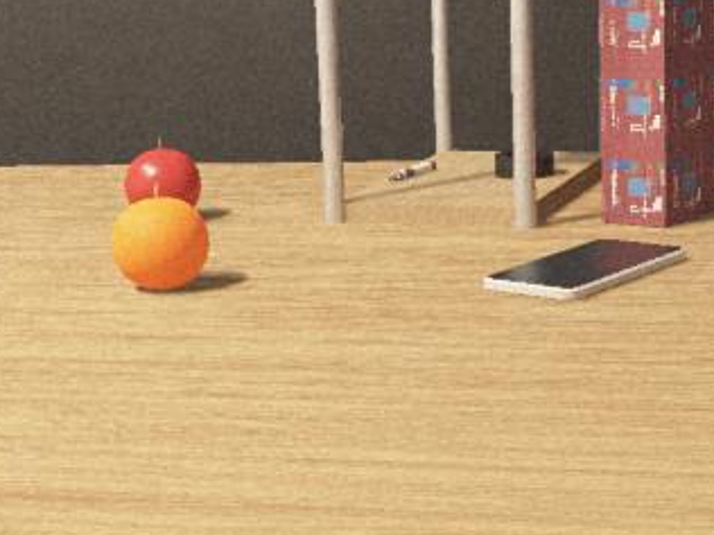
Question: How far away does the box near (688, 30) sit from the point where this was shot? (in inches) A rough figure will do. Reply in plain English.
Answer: 50 inches, roughly.

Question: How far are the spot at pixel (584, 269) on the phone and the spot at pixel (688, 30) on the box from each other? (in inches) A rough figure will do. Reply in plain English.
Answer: That's roughly 10 inches.

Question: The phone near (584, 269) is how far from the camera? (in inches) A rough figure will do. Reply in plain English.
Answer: 43 inches from the camera.

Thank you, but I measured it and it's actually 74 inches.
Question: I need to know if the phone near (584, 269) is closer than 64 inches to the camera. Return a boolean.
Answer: False

